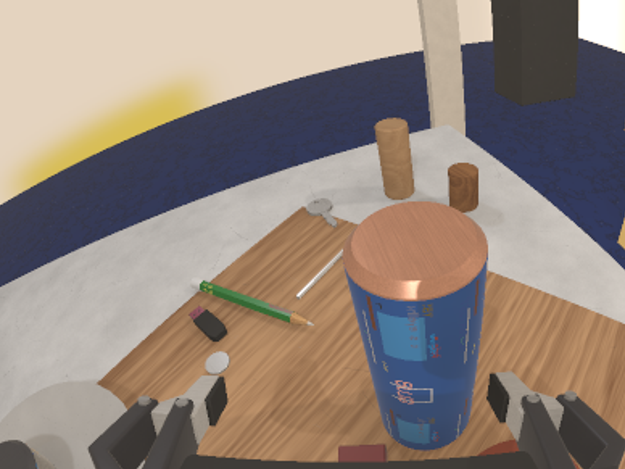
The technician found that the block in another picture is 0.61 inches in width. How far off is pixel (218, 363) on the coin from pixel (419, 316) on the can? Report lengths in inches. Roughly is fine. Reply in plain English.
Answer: Approximately 8 inches.
